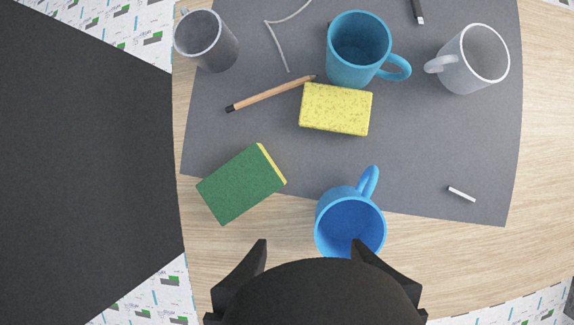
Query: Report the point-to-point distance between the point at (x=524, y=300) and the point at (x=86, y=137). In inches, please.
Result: Somewhere around 81.7 inches.
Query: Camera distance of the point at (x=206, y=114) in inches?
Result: 15.2 inches from the camera.
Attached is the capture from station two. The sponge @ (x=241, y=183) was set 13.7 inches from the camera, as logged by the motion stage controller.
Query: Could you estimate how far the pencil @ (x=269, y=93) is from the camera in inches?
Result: 14.4 inches.
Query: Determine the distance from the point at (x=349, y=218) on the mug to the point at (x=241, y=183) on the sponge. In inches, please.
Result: It comes to 5.9 inches.
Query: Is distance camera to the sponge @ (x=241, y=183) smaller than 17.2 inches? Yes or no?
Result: Yes
